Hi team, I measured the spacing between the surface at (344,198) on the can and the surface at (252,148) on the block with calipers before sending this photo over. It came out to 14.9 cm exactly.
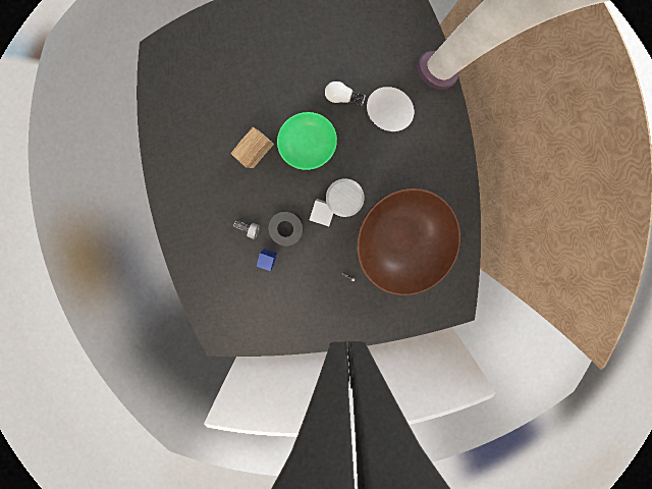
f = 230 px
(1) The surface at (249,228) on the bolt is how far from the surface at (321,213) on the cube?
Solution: The segment joining the surface at (321,213) on the cube and the surface at (249,228) on the bolt has a length of 10.7 cm.
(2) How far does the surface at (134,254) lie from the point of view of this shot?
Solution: The distance between the lens and the surface at (134,254) is 111.7 cm.
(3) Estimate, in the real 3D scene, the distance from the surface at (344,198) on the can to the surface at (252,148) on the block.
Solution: The straight-line distance between the surface at (344,198) on the can and the surface at (252,148) on the block is 14.9 cm.
